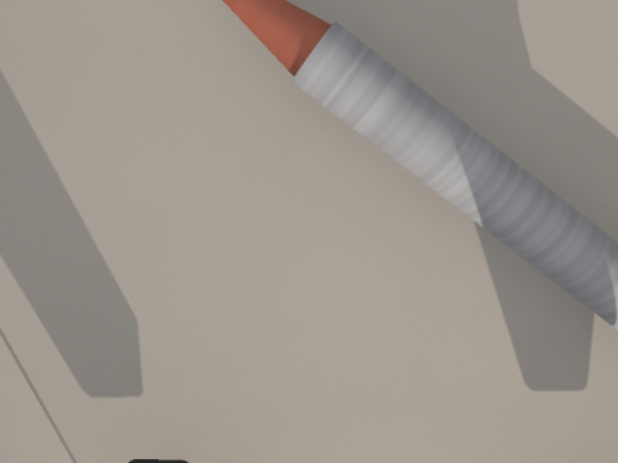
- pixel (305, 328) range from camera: 0.1 m
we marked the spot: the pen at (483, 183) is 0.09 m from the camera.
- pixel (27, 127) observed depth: 0.1 m
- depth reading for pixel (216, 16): 0.09 m
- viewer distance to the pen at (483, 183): 0.09 m
